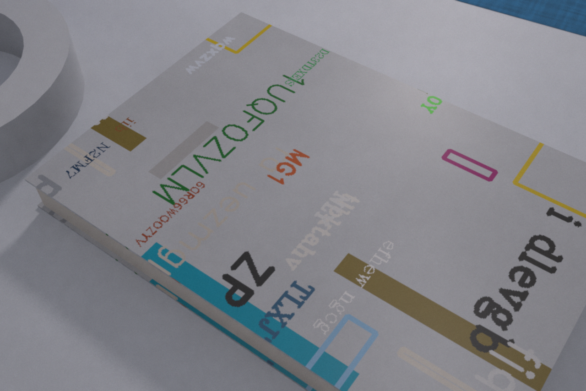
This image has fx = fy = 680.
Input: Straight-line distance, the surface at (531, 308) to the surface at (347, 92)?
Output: 111 millimetres
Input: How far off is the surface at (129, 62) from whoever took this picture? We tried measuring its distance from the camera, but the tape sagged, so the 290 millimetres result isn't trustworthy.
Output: 307 millimetres
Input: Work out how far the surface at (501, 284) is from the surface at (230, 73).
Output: 137 millimetres
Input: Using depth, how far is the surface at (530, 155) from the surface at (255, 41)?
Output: 123 millimetres
